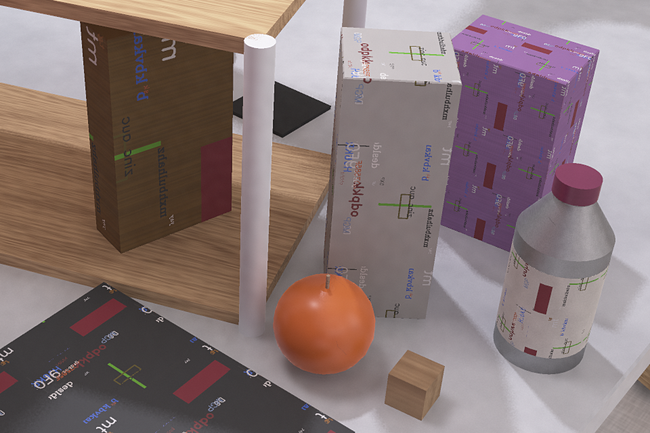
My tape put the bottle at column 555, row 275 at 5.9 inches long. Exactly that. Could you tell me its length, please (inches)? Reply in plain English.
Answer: 5.9 inches.
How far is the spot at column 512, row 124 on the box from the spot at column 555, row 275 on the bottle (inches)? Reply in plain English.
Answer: I get 5.8 inches.
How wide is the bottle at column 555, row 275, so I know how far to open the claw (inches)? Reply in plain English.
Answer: 2.5 inches wide.
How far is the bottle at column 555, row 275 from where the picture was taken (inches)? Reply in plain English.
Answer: The camera is 26.6 inches from the bottle at column 555, row 275.
